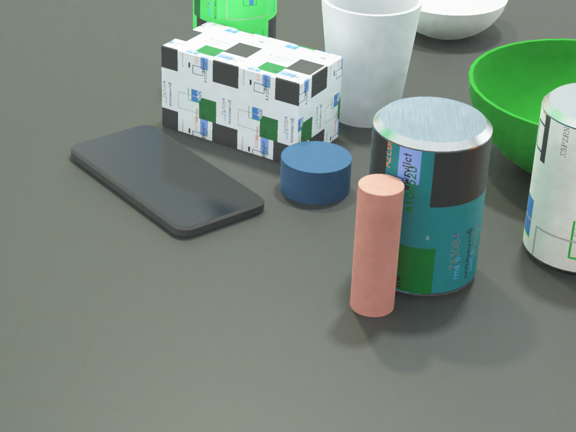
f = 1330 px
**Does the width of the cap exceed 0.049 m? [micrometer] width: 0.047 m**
no

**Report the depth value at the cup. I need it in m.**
0.961 m

